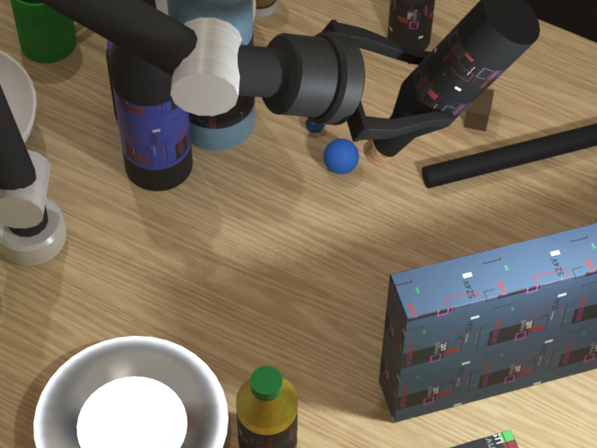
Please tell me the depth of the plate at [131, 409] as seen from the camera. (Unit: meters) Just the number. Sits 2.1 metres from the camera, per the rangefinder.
2.1
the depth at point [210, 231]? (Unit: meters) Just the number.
2.3
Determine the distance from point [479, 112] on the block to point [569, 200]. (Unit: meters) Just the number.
0.2
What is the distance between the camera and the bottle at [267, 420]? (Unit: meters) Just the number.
1.9
